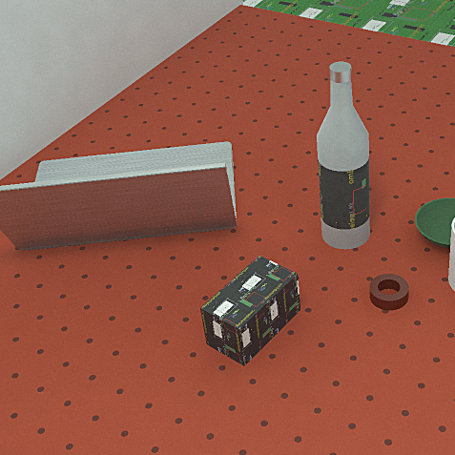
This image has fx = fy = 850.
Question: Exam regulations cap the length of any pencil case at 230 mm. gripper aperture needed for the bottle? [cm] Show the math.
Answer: Distance from the camera ≈ 122.8 cm
Opposite edges: (318, 155), (368, 155)
Size in the image = 368 - 318 = 50 px
True size = distance from the camera · size in the image / focal length = 122.8 · 50 / 850 = 7.2 cm
